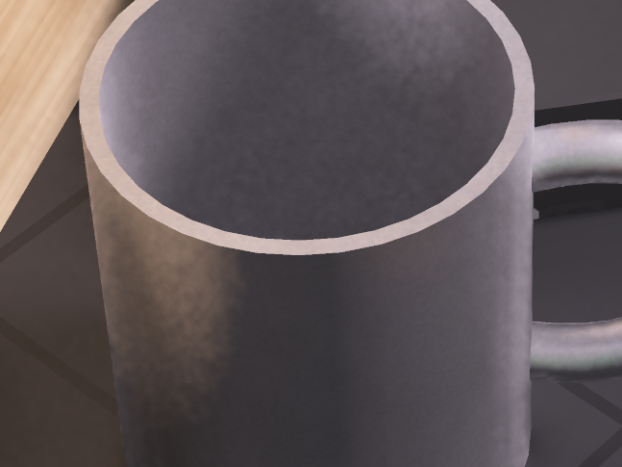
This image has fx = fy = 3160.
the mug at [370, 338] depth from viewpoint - 0.476 metres
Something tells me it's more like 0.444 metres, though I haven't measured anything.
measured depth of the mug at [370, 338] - 0.476 metres
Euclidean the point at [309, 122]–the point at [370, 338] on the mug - 0.069 metres
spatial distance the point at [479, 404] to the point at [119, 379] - 0.059 metres
